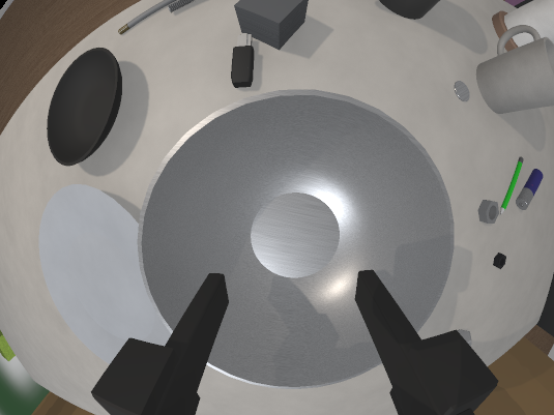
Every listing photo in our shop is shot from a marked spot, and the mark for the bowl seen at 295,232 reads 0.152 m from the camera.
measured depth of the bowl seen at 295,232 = 0.152 m
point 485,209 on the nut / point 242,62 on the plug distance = 0.232 m
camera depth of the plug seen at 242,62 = 0.126 m
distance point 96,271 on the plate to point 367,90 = 0.282 m
